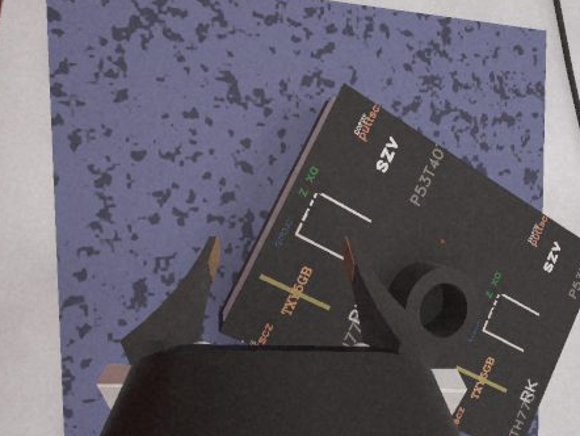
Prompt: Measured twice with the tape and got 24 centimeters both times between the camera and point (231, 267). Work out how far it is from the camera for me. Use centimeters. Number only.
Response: 24

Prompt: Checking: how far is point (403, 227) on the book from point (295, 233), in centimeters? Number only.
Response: 8.6

